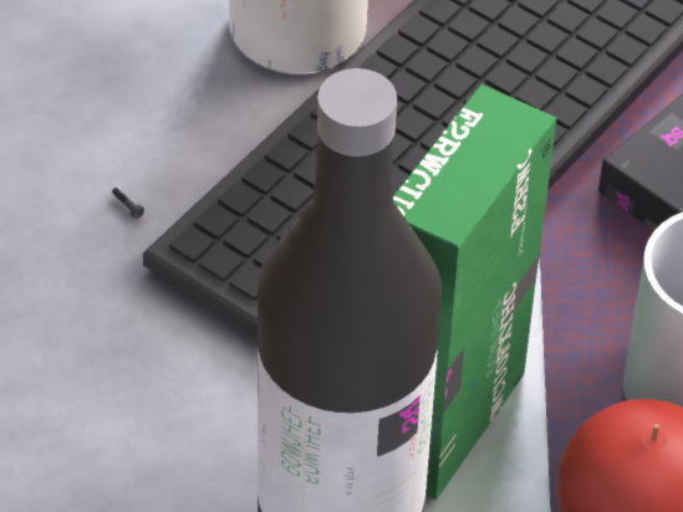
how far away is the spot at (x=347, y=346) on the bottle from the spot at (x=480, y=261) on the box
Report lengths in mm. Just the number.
104
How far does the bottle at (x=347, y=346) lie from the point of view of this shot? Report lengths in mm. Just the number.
1094
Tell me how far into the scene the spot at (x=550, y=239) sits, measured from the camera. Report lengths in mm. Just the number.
1381
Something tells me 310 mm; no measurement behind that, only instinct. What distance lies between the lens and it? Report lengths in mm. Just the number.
1381
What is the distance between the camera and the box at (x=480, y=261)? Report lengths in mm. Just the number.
1173
